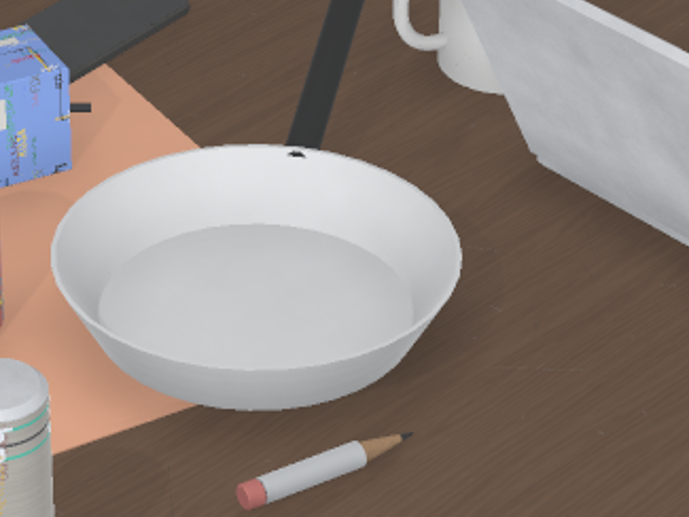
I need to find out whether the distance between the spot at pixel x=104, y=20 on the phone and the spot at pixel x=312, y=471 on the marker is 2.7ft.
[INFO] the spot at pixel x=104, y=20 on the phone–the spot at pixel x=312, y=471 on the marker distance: 1.7ft.
